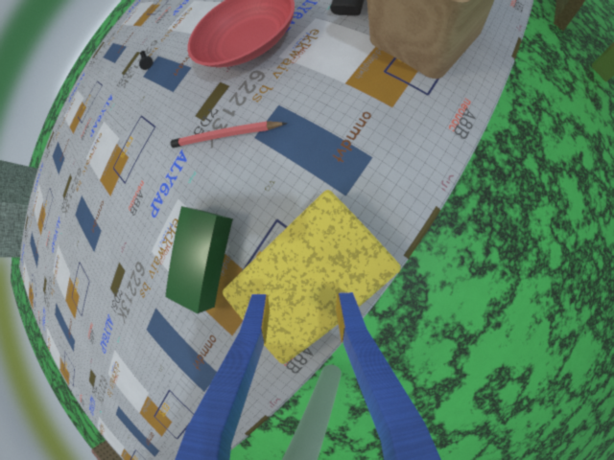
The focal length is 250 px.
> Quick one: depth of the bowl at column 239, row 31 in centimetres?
around 20.3 cm
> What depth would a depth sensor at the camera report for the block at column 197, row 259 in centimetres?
around 17.3 cm
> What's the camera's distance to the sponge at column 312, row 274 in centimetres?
around 15.2 cm
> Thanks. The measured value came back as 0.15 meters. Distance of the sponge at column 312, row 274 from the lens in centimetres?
15 cm
